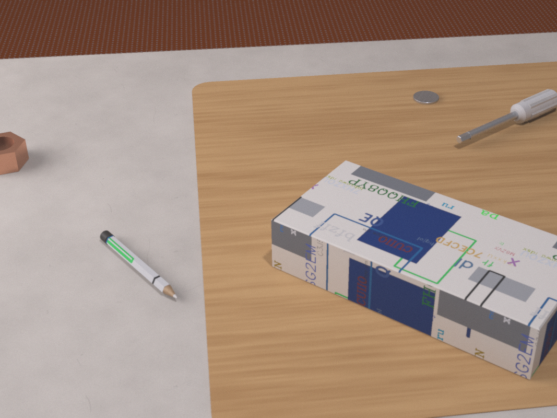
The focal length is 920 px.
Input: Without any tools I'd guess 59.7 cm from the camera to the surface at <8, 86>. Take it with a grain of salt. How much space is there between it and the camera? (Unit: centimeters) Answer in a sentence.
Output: Along the camera's viewing axis, the surface at <8, 86> is 79.8 cm out.
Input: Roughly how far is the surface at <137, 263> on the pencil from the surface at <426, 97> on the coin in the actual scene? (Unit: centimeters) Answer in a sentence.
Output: Going straight from the surface at <137, 263> on the pencil to the surface at <426, 97> on the coin covers 30.9 cm.
